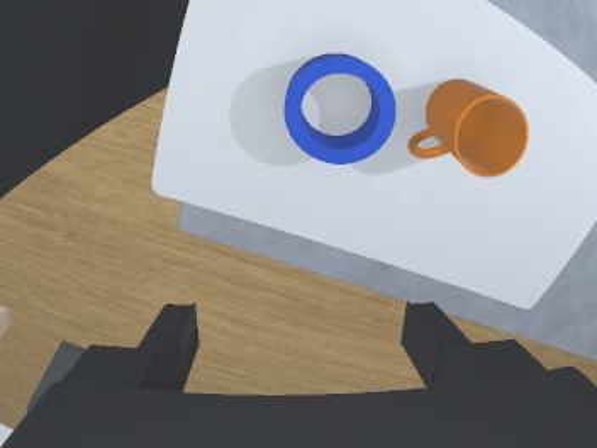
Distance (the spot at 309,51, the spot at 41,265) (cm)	196.9
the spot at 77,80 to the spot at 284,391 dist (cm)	210.9
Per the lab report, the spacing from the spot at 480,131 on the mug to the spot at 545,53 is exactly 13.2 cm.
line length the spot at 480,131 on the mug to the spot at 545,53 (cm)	13.2
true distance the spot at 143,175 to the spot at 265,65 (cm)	122.3
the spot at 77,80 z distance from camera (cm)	50.9
